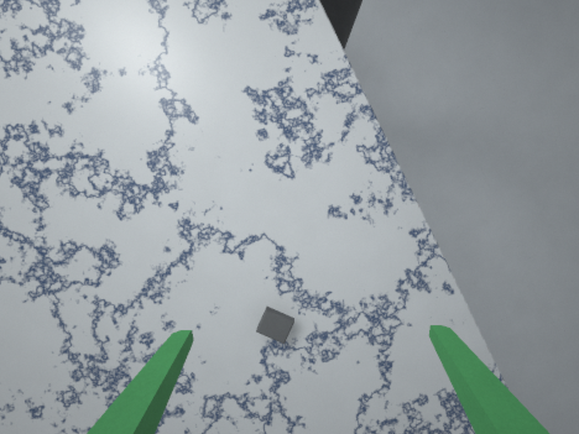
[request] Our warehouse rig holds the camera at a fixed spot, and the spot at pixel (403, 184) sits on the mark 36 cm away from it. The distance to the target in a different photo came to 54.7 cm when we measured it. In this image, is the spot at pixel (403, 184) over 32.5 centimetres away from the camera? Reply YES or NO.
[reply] YES.
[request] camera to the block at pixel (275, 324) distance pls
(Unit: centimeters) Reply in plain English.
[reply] The depth is 35.1 centimetres.
